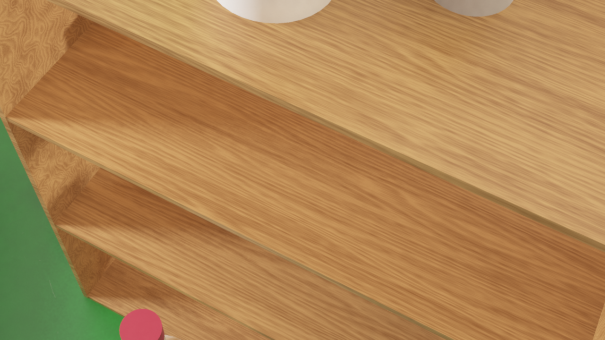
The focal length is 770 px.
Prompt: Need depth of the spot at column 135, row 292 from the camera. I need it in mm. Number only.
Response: 876

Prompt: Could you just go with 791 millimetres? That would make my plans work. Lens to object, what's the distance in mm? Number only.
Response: 876

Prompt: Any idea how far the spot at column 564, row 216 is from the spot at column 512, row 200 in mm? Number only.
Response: 25

